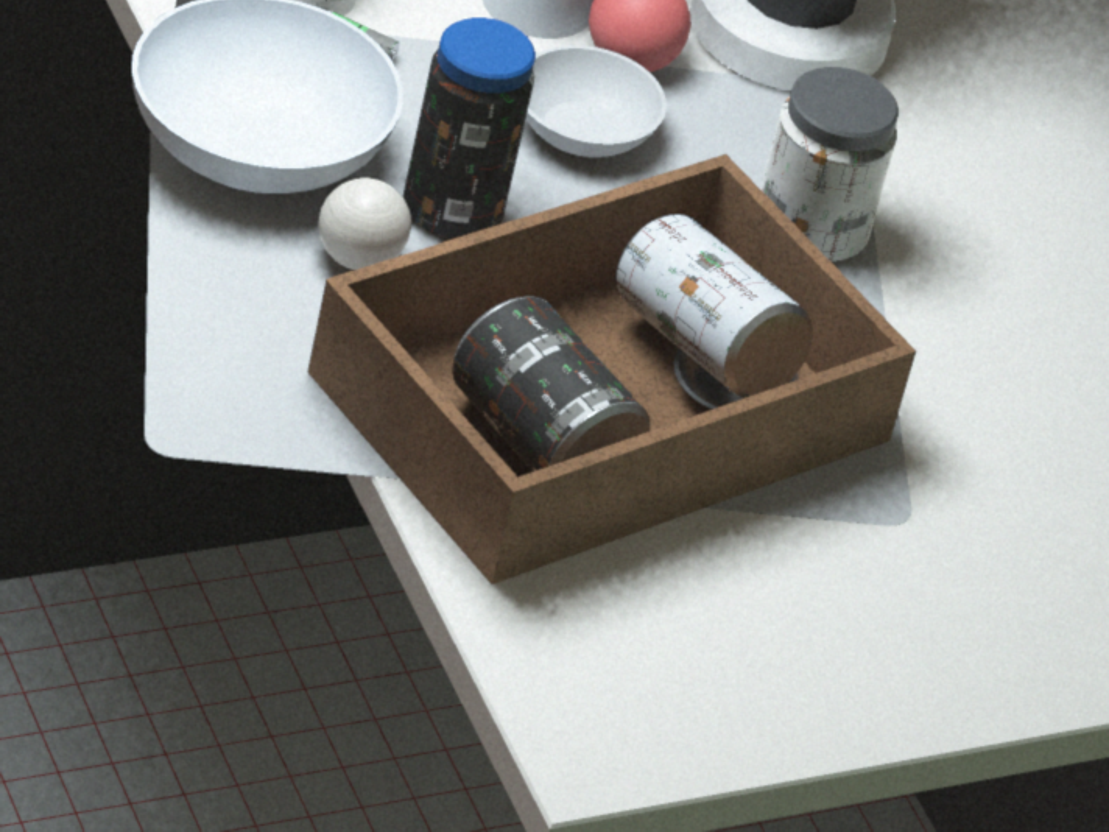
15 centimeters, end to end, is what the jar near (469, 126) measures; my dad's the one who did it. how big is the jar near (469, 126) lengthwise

15 centimeters

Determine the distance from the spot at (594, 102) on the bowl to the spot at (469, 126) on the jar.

~21 centimeters

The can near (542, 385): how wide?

~8 centimeters

